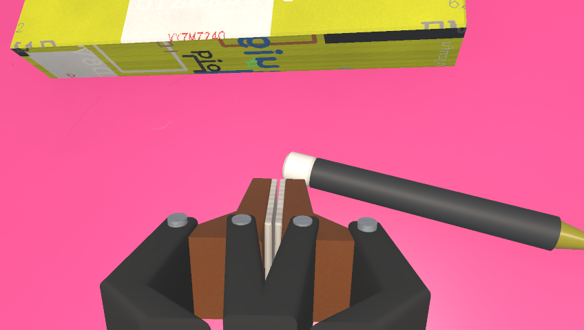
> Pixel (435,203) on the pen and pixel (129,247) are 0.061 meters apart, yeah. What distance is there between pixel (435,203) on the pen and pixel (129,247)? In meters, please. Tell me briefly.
You said it's 0.061 meters.
